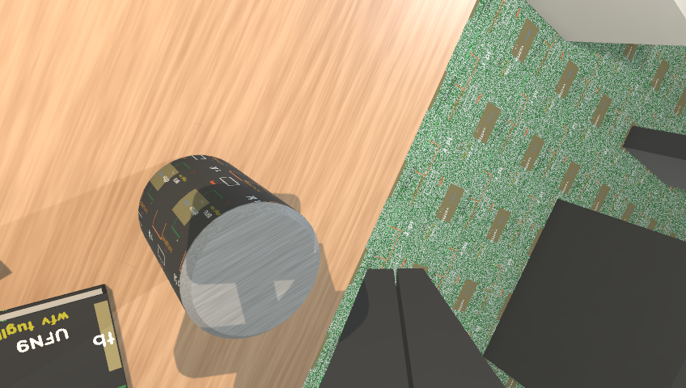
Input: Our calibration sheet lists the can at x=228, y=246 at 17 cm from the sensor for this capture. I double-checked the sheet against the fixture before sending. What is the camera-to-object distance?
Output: 17 cm from the camera.
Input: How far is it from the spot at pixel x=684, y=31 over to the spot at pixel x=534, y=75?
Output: It comes to 32.5 cm.
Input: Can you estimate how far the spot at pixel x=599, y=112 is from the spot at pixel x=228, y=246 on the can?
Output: Straight line: 150.1 cm.
